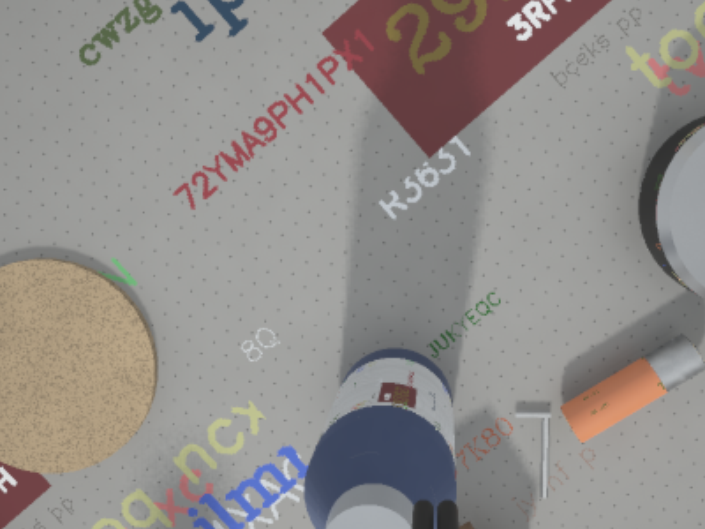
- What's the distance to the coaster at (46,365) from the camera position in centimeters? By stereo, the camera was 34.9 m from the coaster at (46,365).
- That 34.9 m doesn't fit this picture. I'd estimate 34.9 cm.
